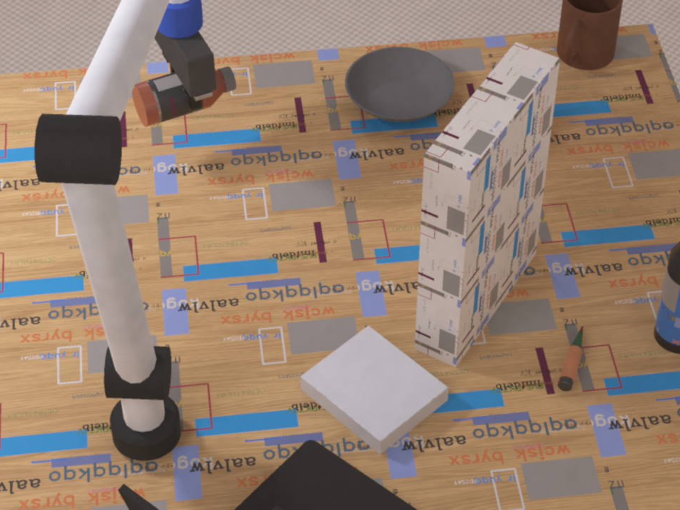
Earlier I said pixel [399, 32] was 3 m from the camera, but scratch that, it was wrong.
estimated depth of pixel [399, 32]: 3.38 m.
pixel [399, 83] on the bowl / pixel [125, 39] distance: 0.72 m.
